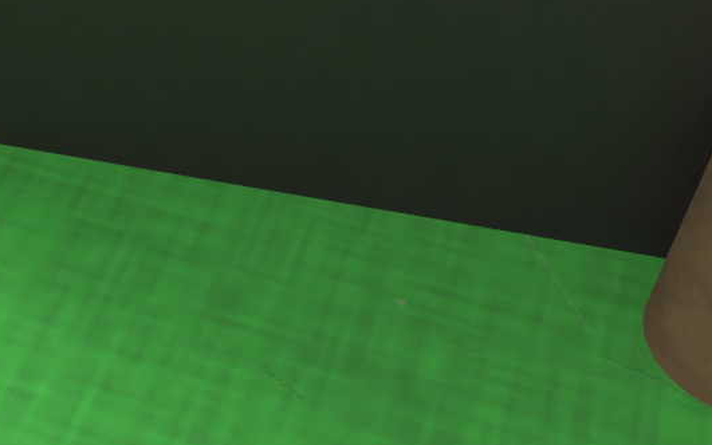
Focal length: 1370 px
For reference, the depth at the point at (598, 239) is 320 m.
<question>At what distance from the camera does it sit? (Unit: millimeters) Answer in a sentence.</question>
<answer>About 316 mm, going by the photo. Is 320 m a typo?</answer>
